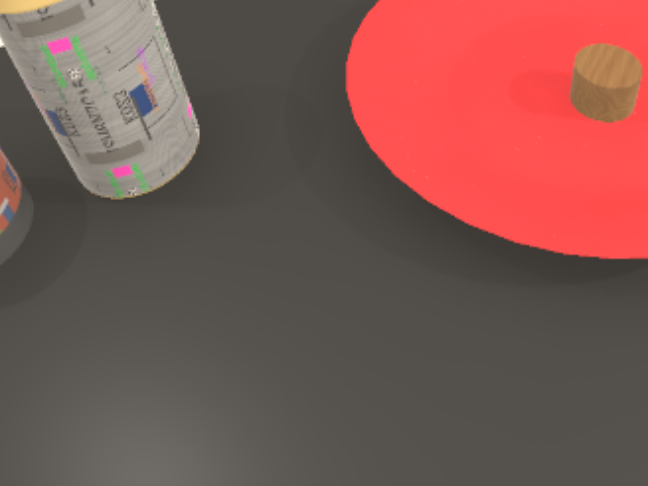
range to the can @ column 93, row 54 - 28 cm
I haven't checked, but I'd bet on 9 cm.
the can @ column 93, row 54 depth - 28 cm
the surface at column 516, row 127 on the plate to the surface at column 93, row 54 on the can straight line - 19 cm
